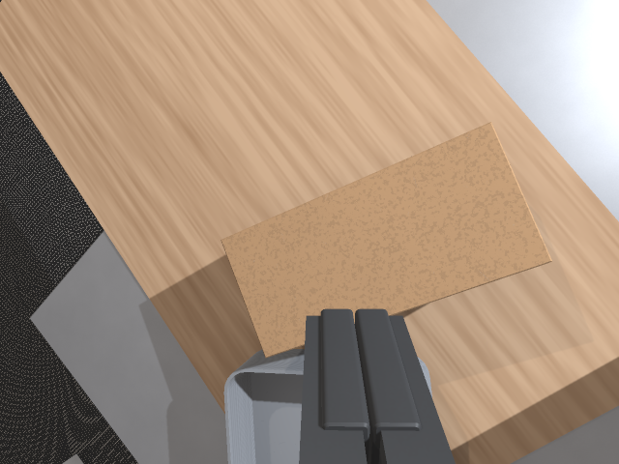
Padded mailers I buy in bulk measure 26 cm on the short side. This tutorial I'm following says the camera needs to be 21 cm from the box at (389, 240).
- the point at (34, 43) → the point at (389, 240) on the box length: 38 cm
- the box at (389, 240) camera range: 22 cm
